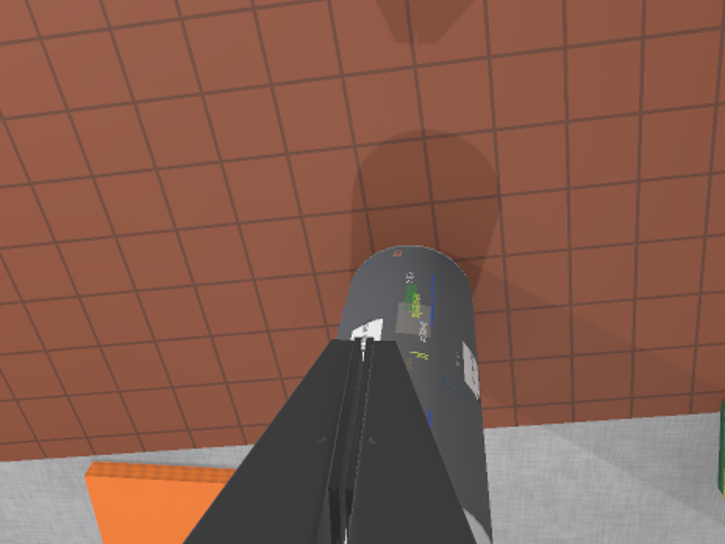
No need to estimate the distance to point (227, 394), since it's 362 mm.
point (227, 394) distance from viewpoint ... 362 mm
